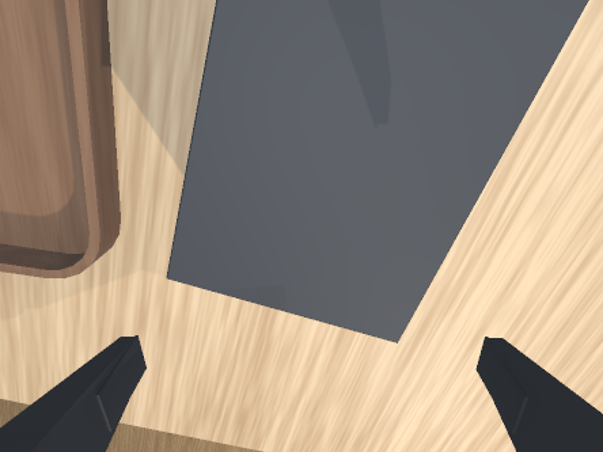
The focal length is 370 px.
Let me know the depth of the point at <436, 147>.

5.5 in

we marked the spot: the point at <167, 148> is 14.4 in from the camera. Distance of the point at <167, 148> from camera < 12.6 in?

no

